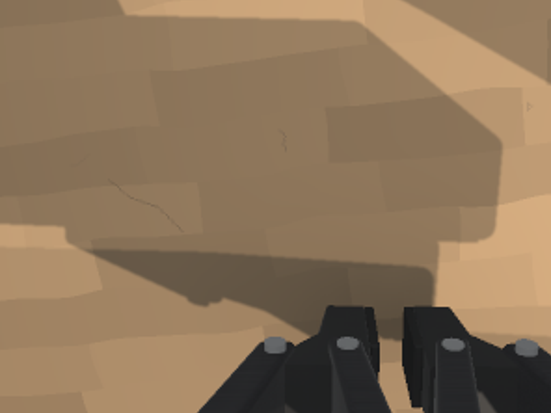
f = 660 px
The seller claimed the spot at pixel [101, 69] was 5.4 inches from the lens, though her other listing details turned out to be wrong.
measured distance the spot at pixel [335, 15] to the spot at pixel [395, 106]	1 inch
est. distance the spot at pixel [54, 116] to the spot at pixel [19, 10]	1 inch
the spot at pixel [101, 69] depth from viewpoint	6.1 inches
